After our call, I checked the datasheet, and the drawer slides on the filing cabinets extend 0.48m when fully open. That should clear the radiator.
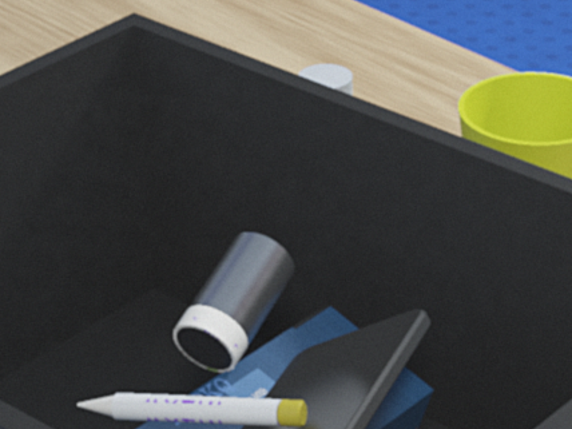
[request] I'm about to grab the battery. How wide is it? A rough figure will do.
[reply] About 0.03m.
